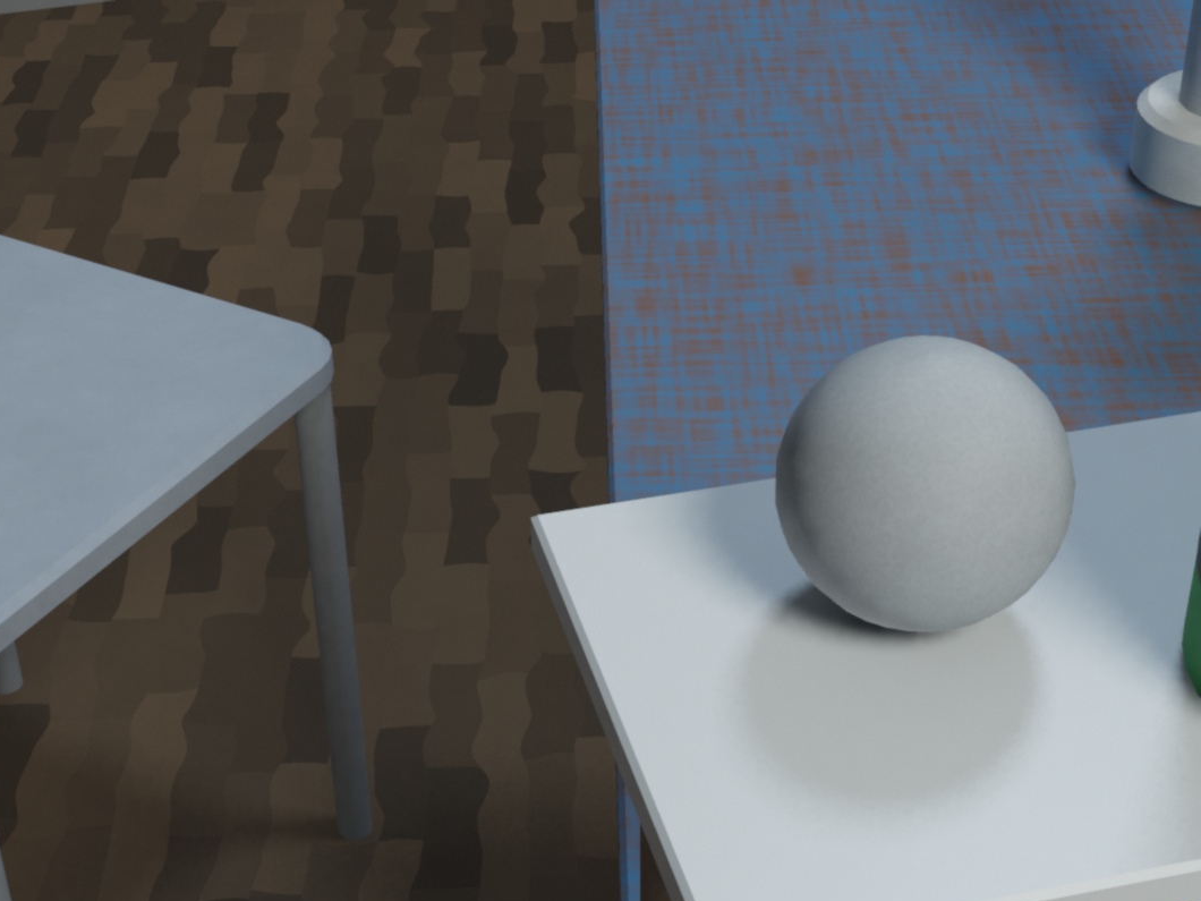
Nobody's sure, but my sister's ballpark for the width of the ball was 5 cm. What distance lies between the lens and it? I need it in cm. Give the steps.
True size ≈ 4.2 cm
Endpoints: (775, 483), (1074, 483)
Size in pixels = 1074 - 775 = 299 px
Focal length ≈ 2220 px
Depth = focal length * true size / size in pixels = 2220 * 4.2 / 299 = 31.2 cm
